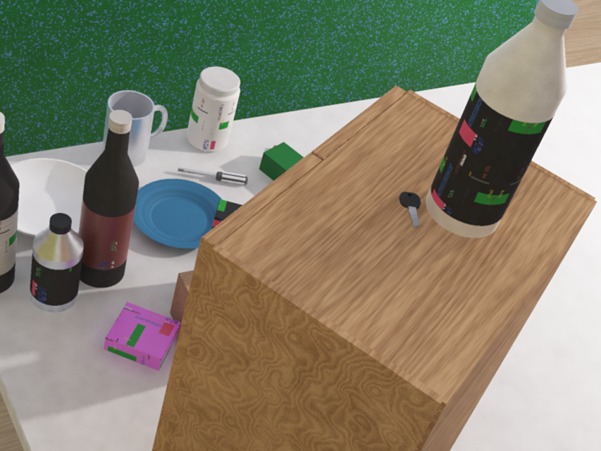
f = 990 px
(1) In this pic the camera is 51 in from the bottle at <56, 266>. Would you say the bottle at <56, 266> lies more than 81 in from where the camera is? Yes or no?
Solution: No
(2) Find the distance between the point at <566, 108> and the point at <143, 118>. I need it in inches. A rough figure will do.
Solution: About 37 in
